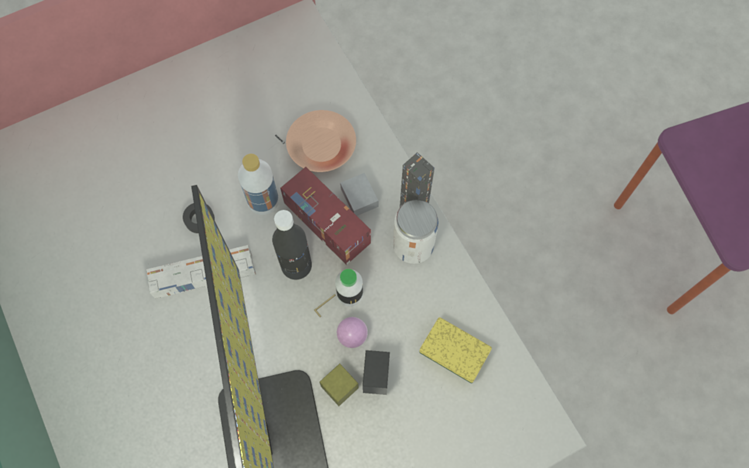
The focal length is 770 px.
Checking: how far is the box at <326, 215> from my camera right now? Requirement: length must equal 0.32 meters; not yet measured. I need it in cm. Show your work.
Real size ≈ 19.3 cm
Edges: (290, 179), (362, 250)
Size in the image = sqrt((362 - 290)^2 + (250 - 179)^2) = 101 px
Depth = focal length * real size / size in the image = 770 * 19.3 / 101 = 147.1 cm
